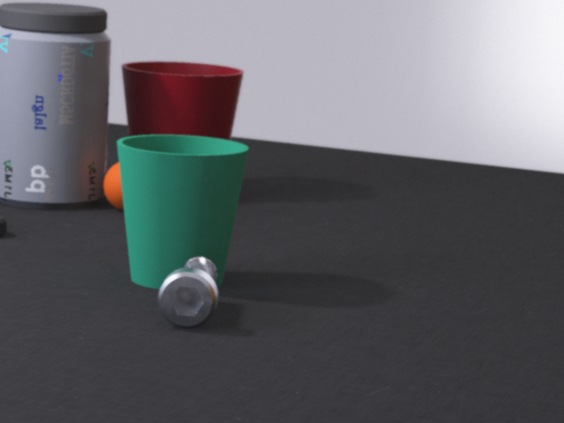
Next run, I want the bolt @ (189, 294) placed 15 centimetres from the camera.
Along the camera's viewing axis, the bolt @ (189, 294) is 101 centimetres out.
